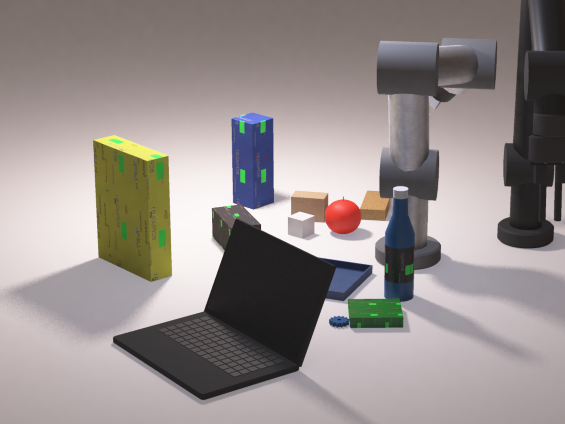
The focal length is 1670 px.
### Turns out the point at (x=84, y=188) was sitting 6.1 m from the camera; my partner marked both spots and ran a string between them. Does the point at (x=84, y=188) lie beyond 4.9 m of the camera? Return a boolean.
true

